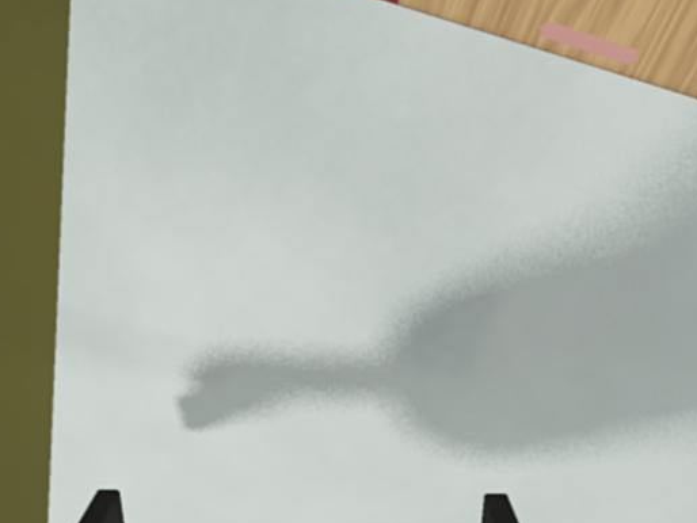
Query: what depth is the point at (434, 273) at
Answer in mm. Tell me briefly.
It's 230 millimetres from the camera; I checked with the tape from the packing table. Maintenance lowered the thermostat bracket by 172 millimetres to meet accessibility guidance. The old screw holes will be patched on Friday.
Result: It's 230 millimetres, as stated.
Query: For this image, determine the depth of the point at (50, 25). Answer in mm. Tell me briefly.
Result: The depth is 1215 millimetres.
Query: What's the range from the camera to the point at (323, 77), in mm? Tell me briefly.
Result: 193 millimetres from the camera.
